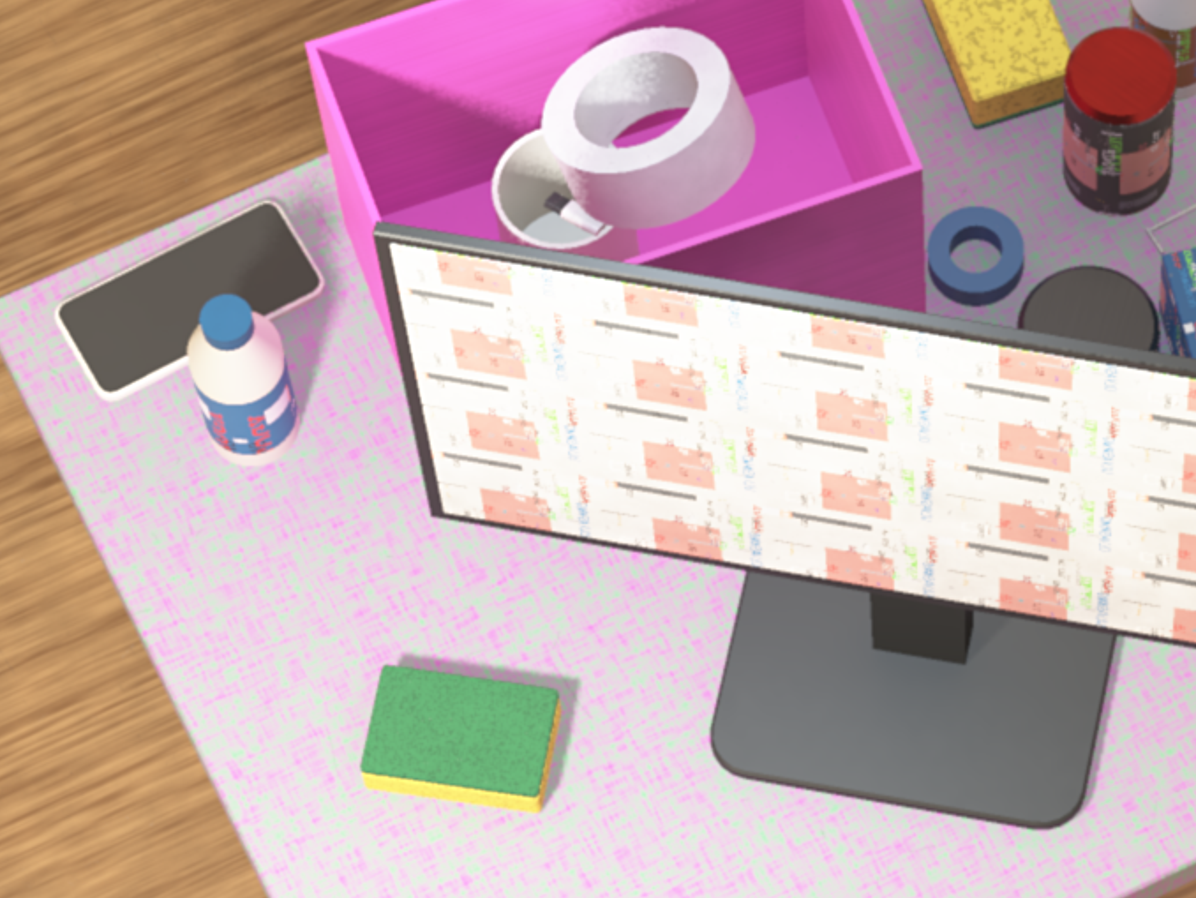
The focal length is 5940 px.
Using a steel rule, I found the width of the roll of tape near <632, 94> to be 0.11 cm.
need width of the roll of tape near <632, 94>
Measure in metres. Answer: I think there's been a mix-up: it looks like 0.11 m, not 0.11 cm.
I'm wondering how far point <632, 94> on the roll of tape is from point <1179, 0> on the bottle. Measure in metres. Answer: 0.33 m
